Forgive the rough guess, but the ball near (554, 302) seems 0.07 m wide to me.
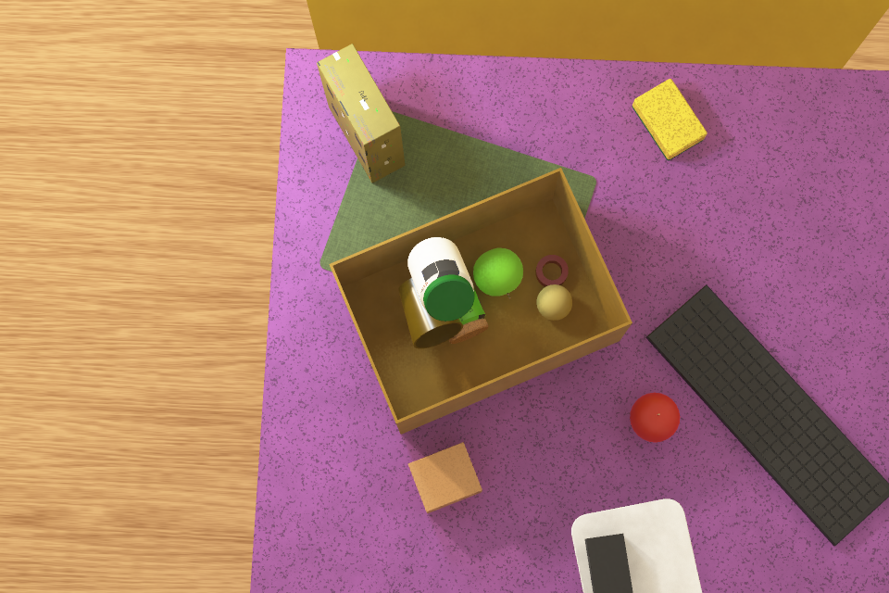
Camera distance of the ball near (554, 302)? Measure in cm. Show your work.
Physical span ≈ 5.4 cm
Opposite edges: (542, 290), (566, 314)
Span in pixels = √((566 − 542)² + (314 − 290)²) = 34 px
Focal length ≈ 1430 px
Depth = focal length × physical span / span in pixels = 1430 × 5.4 / 34 = 227.1 cm
